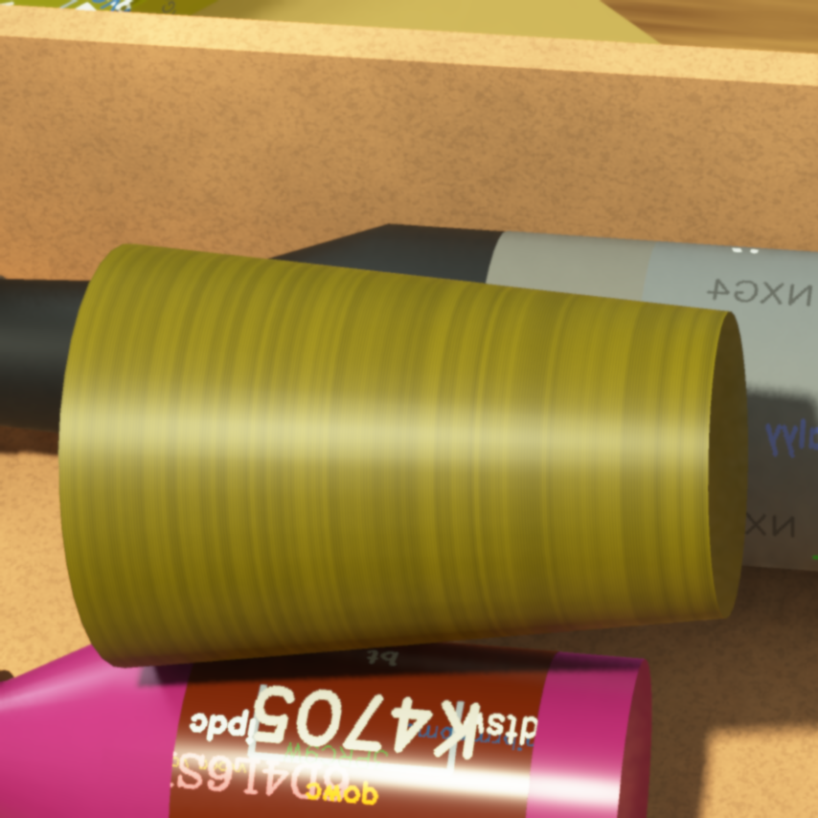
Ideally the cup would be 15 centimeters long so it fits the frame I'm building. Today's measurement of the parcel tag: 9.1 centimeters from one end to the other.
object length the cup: 11.3 centimeters.
